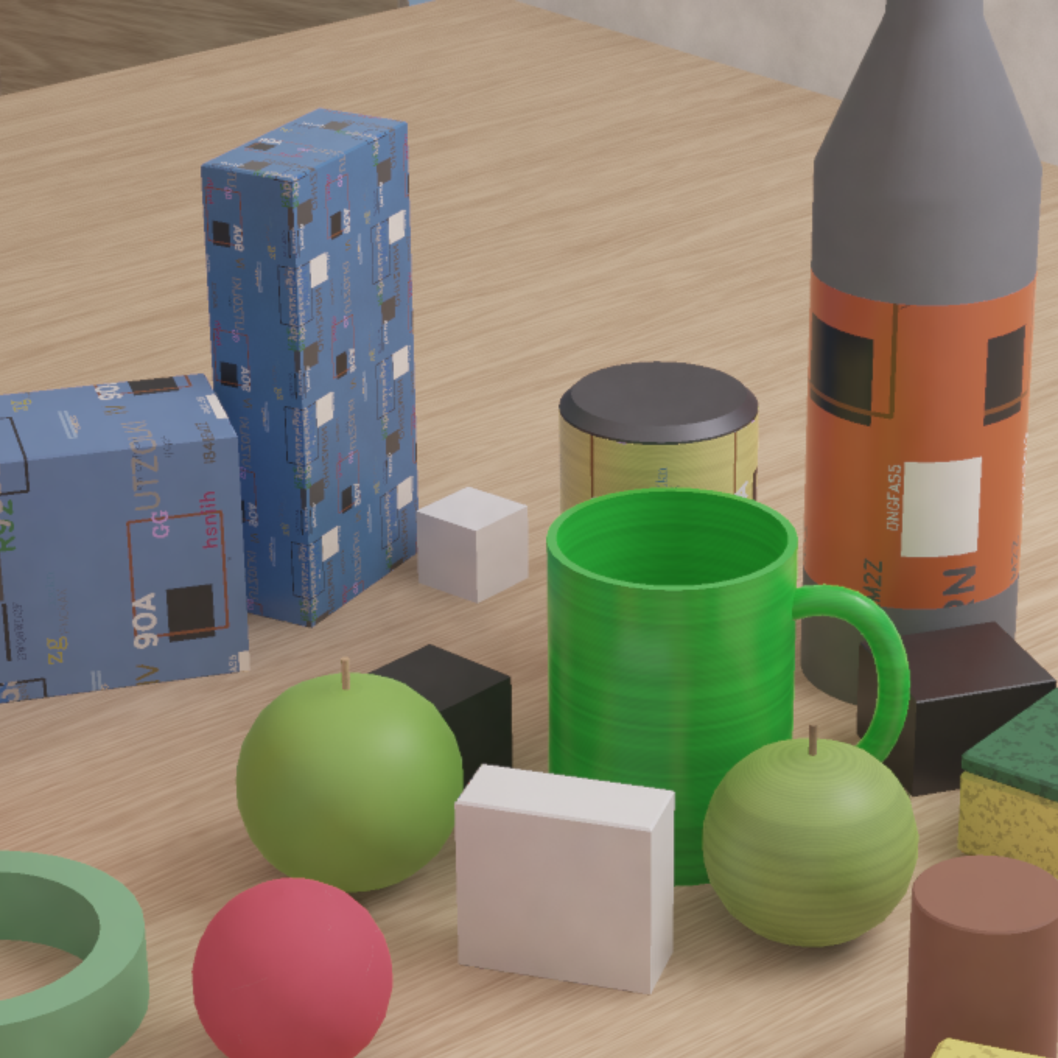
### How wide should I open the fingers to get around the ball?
Measured across, the ball comes to 0.06 metres.

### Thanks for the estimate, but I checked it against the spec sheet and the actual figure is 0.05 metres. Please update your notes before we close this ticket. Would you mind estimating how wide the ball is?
In reality, the ball is 0.05 metres wide.

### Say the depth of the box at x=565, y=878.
The box at x=565, y=878 has a depth from the camera of 0.87 metres.

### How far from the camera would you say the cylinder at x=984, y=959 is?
The cylinder at x=984, y=959 sits 0.8 metres from the camera.

